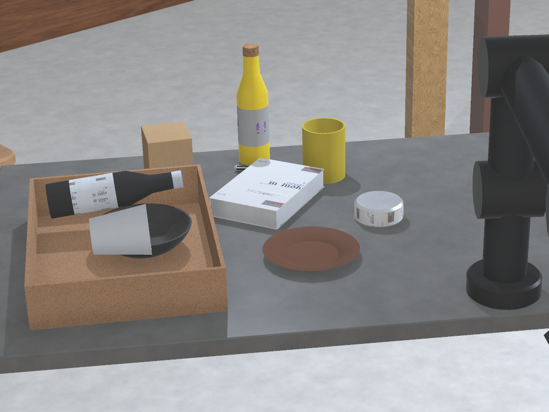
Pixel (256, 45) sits 2.42m from the camera.
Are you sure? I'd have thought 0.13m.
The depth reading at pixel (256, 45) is 2.42m.
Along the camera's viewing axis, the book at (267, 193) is 2.29m out.
